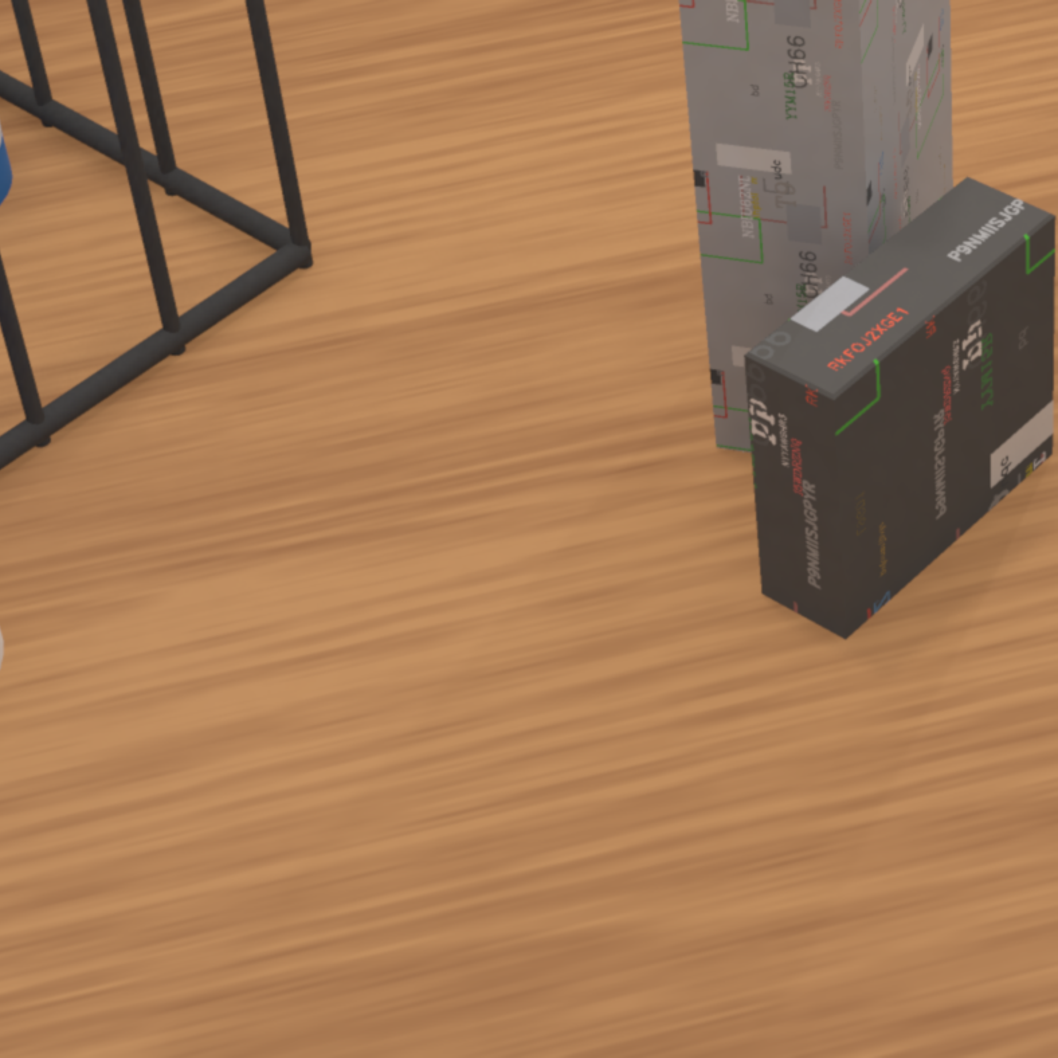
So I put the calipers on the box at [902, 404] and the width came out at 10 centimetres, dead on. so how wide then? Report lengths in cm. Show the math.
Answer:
True size = 10.0 cm (from the question)
There's nothing to calculate: the width is 10.0 cm.
